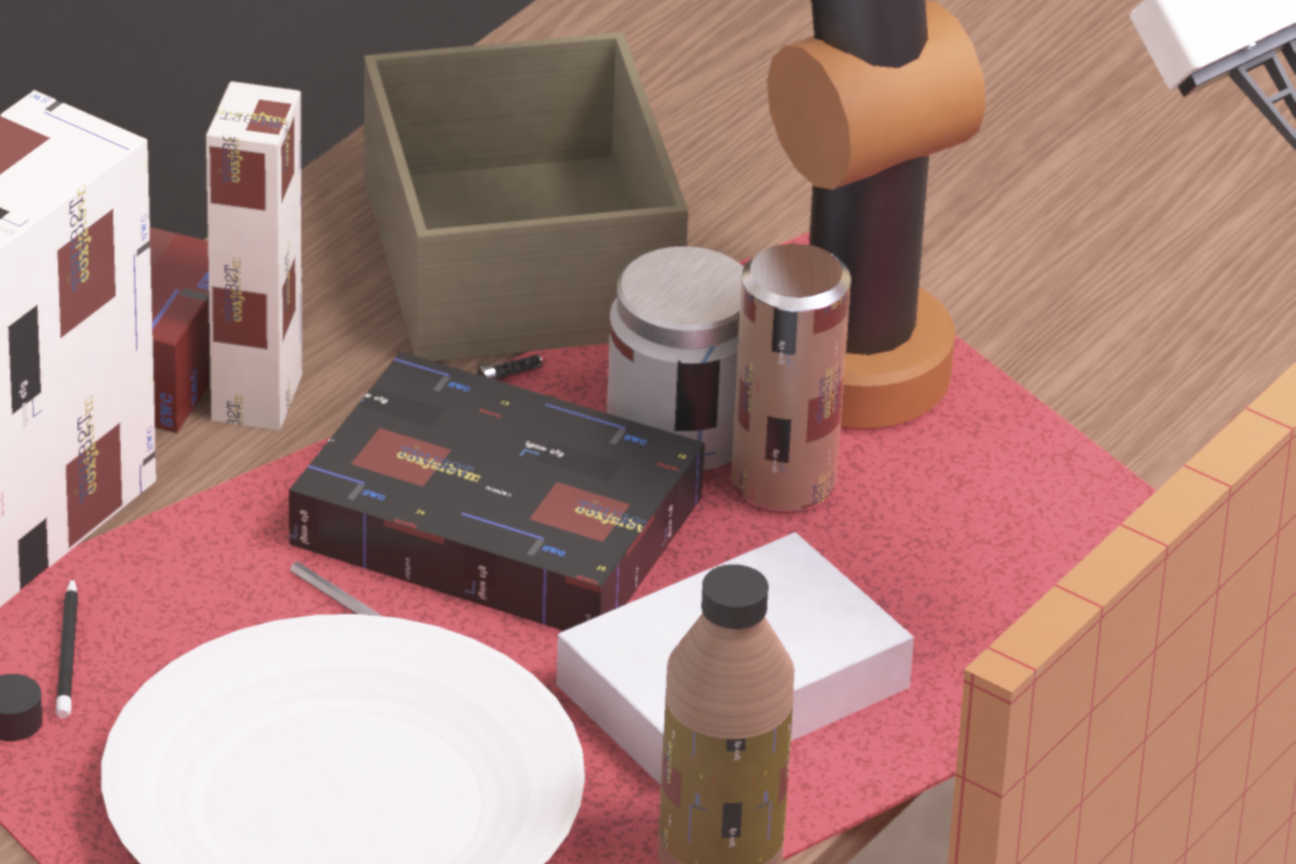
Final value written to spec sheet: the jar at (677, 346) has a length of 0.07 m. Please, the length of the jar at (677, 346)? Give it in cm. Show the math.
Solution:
Real size = 7.0 cm (from the question)
Answer: 7.0 cm
